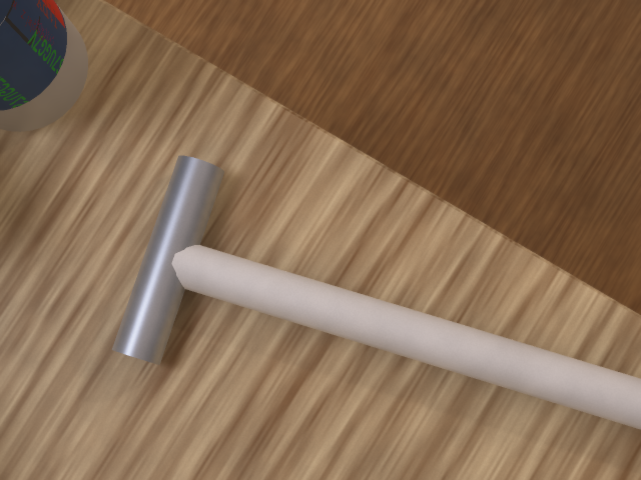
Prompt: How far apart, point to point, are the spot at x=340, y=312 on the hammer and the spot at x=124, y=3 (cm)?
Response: 99.2cm

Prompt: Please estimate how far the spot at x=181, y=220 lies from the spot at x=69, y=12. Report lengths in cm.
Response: 15.1cm

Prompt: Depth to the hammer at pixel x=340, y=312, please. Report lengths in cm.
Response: 55.2cm

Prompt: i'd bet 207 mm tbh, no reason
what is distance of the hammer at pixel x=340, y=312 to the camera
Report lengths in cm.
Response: 55.2cm

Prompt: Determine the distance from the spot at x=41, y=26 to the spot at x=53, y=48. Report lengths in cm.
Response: 2.2cm

